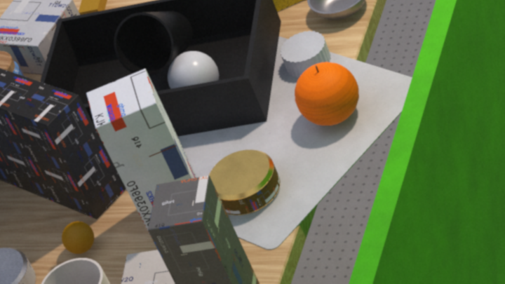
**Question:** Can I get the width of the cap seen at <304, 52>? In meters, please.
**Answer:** 0.06 metres

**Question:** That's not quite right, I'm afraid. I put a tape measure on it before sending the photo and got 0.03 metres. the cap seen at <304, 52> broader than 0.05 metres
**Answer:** no

